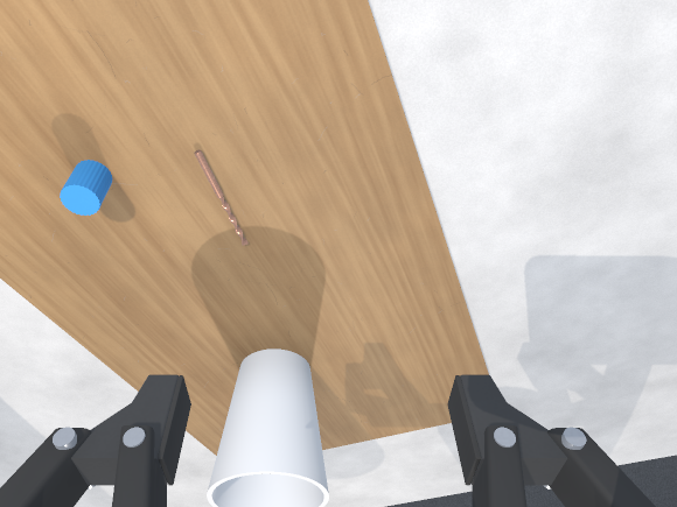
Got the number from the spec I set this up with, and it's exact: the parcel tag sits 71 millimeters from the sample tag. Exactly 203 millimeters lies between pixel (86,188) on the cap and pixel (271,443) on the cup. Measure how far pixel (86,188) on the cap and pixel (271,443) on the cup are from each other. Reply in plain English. The Euclidean distance from pixel (86,188) on the cap to pixel (271,443) on the cup measures 203 millimeters.
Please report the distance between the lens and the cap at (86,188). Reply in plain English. Relative to the camera, the cap at (86,188) sits at a depth of 272 millimeters.
